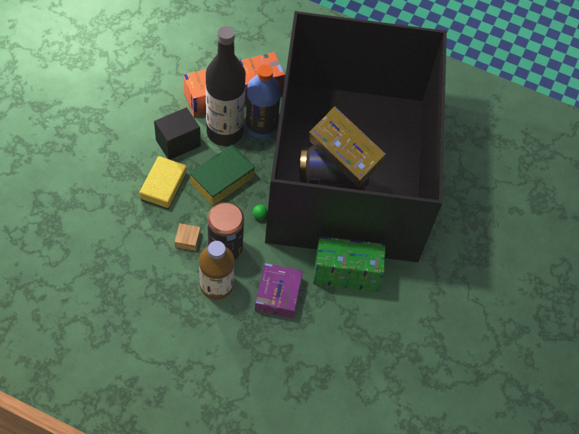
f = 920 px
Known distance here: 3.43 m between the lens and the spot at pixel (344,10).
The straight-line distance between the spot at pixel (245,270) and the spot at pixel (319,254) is 0.18 m.
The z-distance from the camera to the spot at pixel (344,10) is 3.43 m.
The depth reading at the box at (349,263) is 1.98 m.
